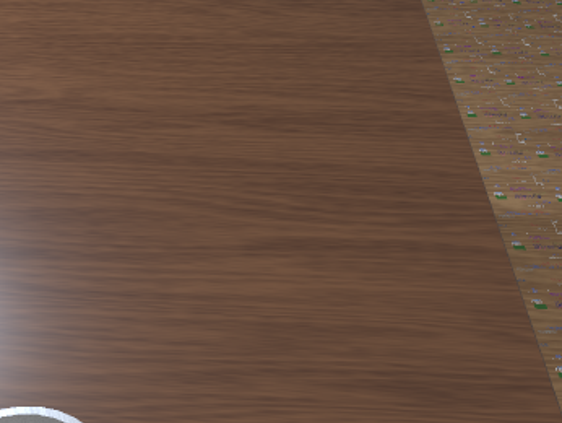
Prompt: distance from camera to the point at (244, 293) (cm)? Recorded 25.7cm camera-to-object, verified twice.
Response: 25.7cm.

